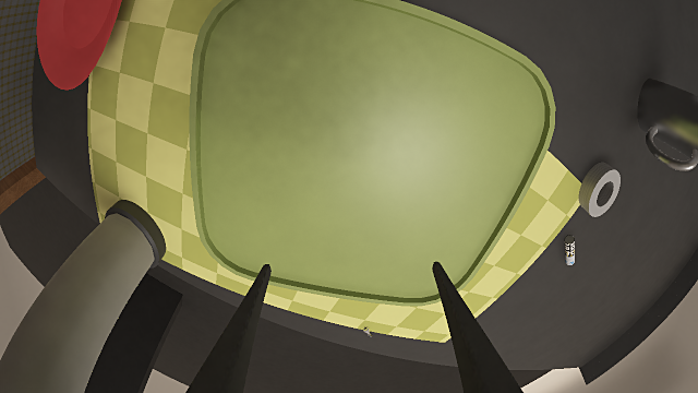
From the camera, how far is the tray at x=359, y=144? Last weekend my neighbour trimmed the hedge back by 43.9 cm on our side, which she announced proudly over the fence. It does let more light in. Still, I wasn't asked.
18.3 cm
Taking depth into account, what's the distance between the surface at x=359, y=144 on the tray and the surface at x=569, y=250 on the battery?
28.7 cm
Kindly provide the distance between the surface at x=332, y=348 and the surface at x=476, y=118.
172.9 cm
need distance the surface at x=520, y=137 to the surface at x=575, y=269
26.9 cm
